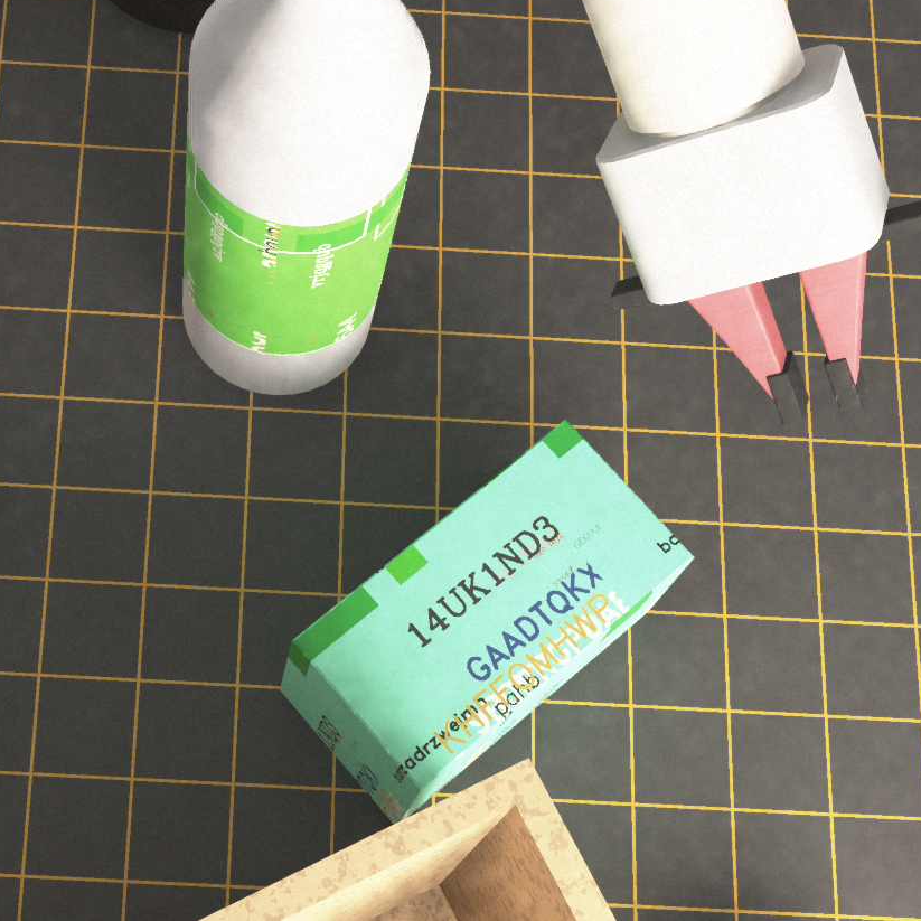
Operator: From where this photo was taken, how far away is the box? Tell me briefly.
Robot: 69 centimetres, roughly.
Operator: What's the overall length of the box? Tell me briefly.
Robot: My estimate is 14.3 centimetres.
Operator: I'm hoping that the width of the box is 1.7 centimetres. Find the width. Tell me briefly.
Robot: It's about 7 centimetres across.
